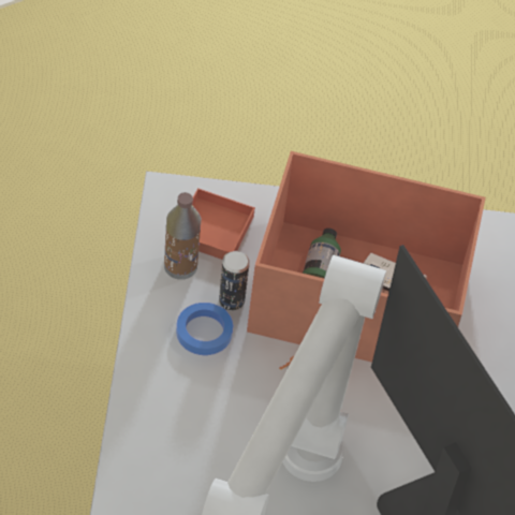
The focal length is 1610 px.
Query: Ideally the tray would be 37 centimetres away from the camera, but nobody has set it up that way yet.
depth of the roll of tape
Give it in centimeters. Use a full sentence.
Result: The z-distance from the camera to the roll of tape is 314 centimetres.
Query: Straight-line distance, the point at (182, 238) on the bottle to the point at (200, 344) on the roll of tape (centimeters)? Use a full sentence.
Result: From the point at (182, 238) on the bottle to the point at (200, 344) on the roll of tape it is 21 centimetres.
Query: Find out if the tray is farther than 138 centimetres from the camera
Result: Yep
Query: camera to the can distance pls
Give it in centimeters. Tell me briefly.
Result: The camera is separated from the can by 314 centimetres.
